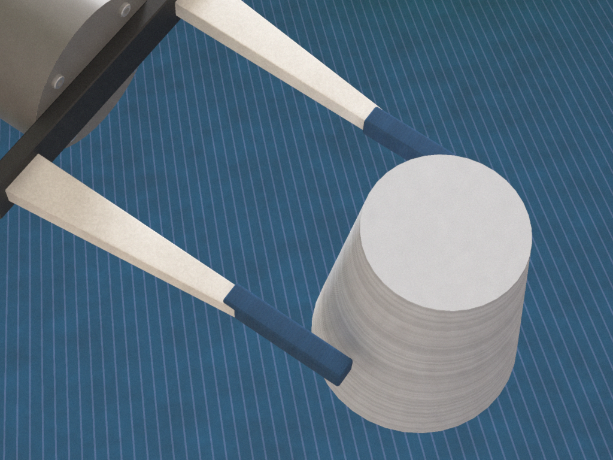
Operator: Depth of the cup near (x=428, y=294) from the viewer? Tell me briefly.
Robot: Roughly 37 centimeters.
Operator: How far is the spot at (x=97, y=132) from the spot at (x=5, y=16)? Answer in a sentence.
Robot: It's about 185 centimeters.
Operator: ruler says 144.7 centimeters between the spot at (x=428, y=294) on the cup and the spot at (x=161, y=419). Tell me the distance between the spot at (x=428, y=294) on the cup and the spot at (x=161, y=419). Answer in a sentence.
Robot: That's given as 144.7 centimeters.
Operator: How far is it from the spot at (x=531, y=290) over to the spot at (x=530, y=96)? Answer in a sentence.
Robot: I get 47.7 centimeters.
